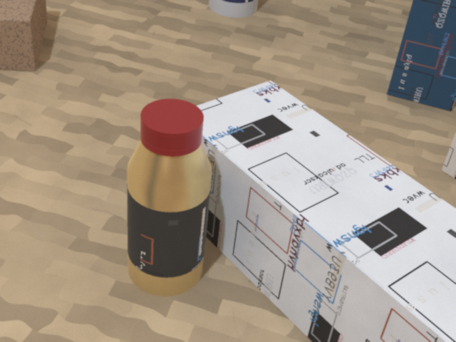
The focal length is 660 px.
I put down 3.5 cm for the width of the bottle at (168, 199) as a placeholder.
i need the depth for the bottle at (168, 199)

31.6 cm

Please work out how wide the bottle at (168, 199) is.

4.1 cm

